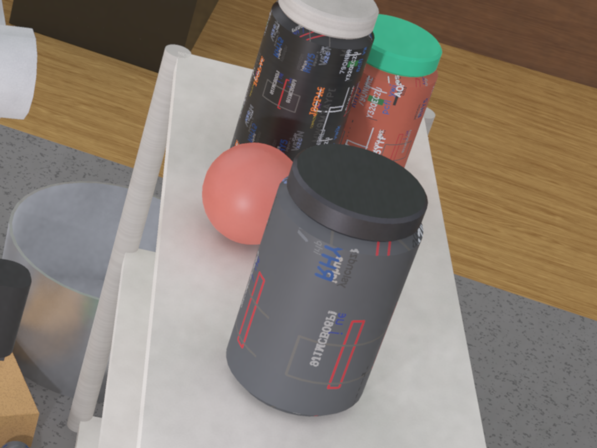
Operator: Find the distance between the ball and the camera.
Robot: about 96.8 cm
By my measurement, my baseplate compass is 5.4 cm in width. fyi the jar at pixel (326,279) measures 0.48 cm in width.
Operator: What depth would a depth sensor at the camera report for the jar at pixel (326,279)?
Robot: about 82.2 cm
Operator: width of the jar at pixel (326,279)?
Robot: That 0.48 cm doesn't fit this picture. I'd estimate 8 cm.
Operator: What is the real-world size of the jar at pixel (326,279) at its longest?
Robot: about 15.1 cm
